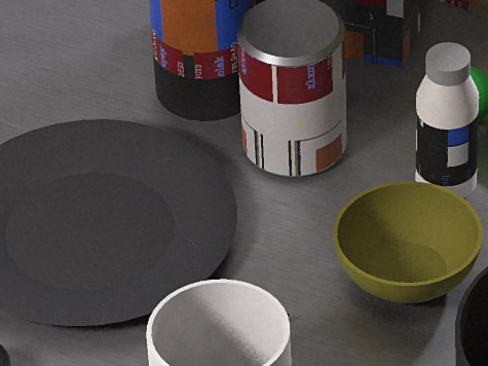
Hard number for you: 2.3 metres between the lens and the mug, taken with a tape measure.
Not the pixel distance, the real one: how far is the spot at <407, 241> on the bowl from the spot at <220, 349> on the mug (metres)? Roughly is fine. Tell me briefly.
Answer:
0.2 metres
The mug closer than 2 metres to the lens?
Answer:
nope
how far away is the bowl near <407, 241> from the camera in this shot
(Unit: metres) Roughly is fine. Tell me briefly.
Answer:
That's 2.4 metres.
